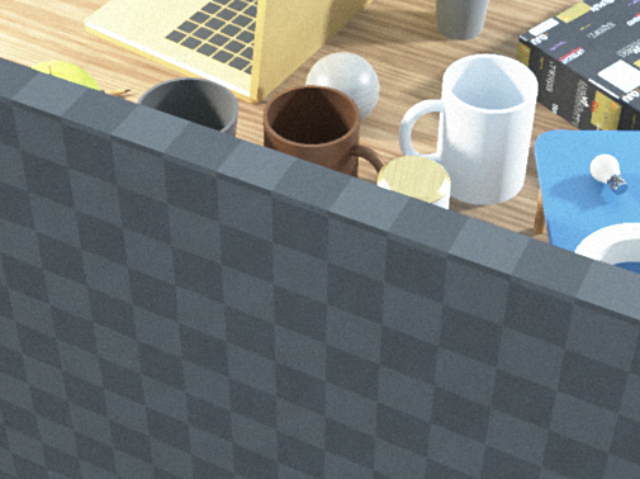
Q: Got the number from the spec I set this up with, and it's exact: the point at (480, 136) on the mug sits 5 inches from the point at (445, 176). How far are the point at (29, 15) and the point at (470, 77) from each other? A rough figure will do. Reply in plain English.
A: I get 18 inches.
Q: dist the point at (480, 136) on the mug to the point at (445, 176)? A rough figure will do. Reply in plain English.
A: I get 5 inches.
